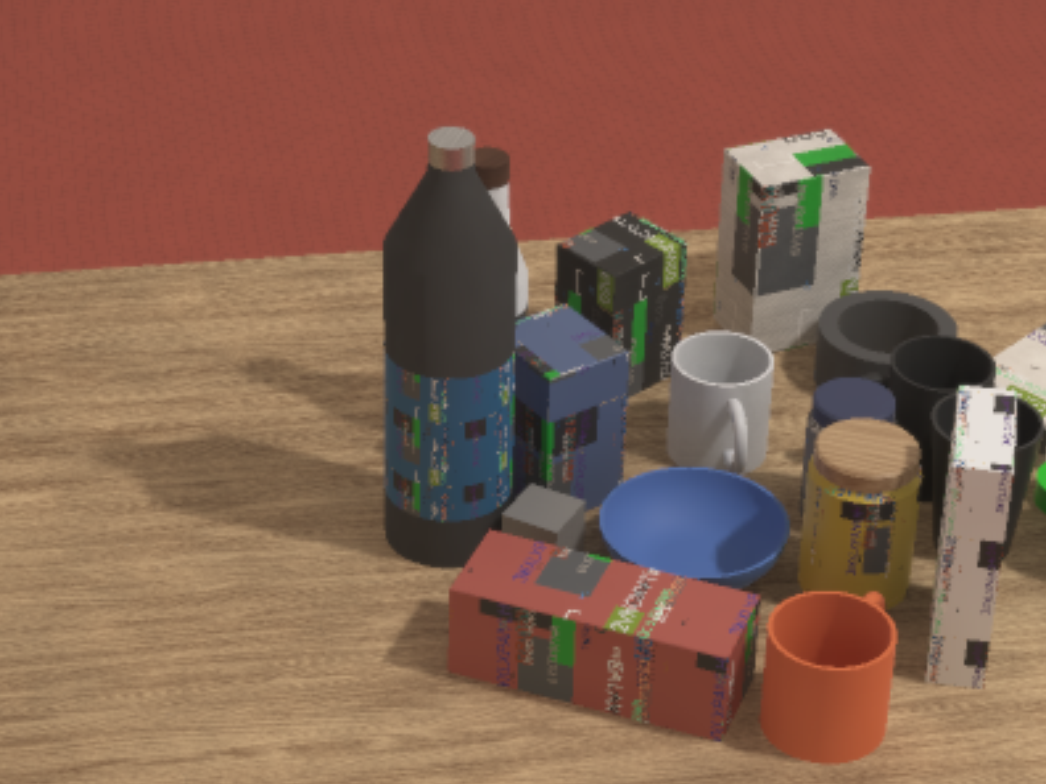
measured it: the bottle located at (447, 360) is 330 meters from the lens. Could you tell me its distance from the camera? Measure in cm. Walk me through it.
330 meters can't be right, so I'll go by the picture.
Actual size ≈ 8.5 cm
Edge pixels: (384, 347), (513, 347)
Size in pixels = 513 − 384 = 129 px
Focal length ≈ 2940 px
Distance from the camera = focal length × actual size / size in pixels = 2940 × 8.5 / 129 = 193.7 cm
